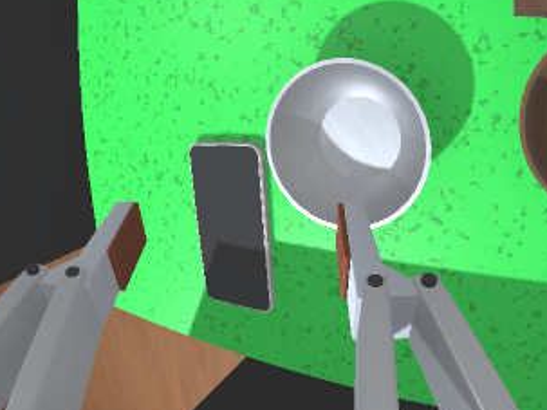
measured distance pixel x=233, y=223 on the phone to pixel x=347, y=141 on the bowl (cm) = 12.1
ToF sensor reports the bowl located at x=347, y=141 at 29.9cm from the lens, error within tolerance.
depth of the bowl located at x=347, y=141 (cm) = 29.9
